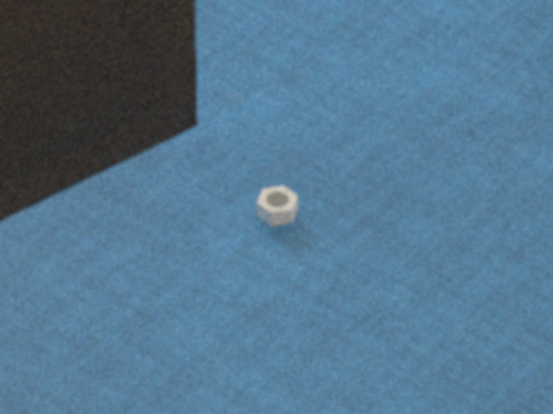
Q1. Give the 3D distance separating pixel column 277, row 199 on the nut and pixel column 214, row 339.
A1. 5.4 cm

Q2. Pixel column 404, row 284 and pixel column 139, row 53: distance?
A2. 15.8 cm

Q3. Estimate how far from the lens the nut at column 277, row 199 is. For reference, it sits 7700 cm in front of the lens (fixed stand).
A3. Roughly 93.1 cm. The 7700 cm figure must have the wrong number or unit.

